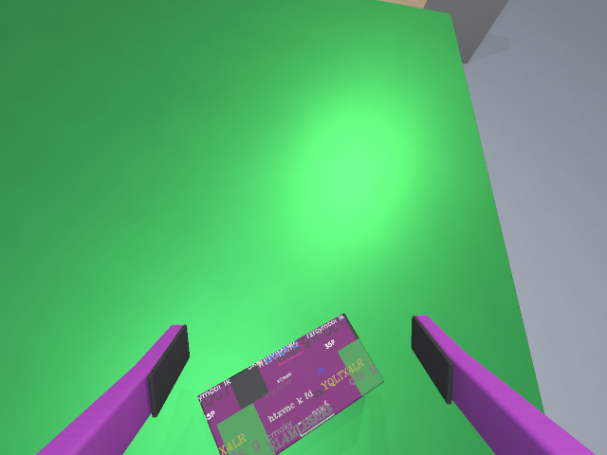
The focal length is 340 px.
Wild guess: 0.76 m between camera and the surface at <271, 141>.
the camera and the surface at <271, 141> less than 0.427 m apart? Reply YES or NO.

YES

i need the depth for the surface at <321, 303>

0.211 m

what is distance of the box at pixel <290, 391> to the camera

0.162 m

